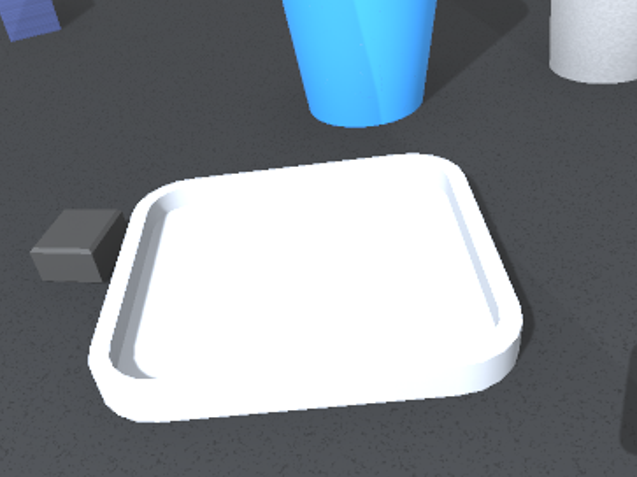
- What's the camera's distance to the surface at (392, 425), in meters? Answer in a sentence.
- Measured from the camera, the surface at (392, 425) is 0.177 metres away.
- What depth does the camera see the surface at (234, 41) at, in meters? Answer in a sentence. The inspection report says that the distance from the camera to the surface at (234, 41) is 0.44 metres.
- Along the camera's viewing axis, the surface at (234, 41) is 0.44 metres out.
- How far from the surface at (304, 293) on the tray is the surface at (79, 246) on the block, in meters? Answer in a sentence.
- Between the surface at (79, 246) on the block and the surface at (304, 293) on the tray, the distance is 0.082 metres.
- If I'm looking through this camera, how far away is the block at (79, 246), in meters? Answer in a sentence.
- Relative to the camera, the block at (79, 246) sits at a depth of 0.233 metres.
